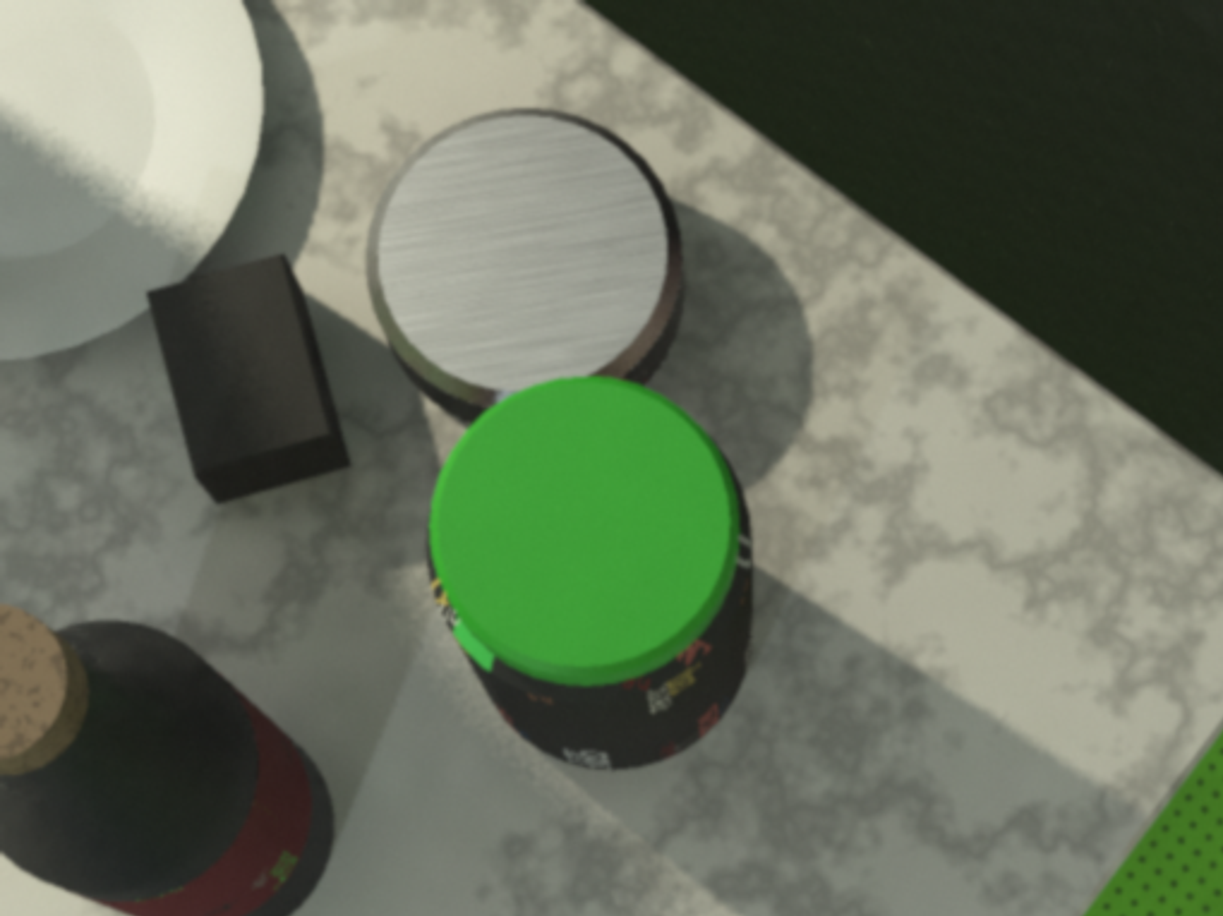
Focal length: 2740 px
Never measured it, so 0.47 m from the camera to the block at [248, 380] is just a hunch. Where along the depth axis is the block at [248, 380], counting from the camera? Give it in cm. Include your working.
Actual size ≈ 4.0 cm
Endpoints: (172, 400), (321, 359)
Size in the image = √((321 − 172)² + (400 − 359)²) = 155 px
Depth = focal length × actual size ÷ size in the image = 2740 × 4.0 ÷ 155 = 70.7 cm
